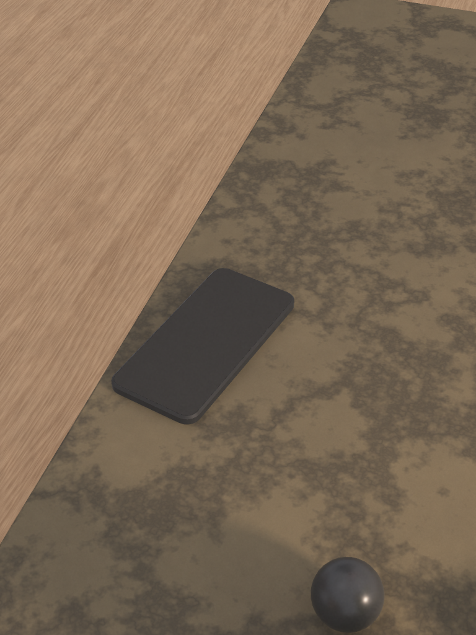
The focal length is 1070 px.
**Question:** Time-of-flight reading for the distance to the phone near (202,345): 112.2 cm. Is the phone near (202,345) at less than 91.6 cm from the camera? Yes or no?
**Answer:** no

